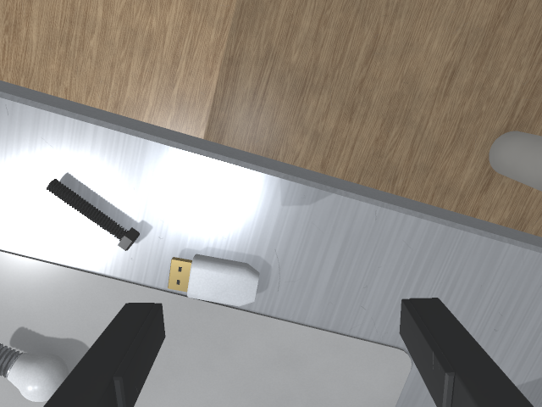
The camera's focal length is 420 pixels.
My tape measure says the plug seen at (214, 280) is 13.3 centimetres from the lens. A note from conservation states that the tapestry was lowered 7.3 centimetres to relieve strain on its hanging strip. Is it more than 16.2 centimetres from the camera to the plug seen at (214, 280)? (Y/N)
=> N
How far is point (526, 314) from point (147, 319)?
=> 12.6 centimetres
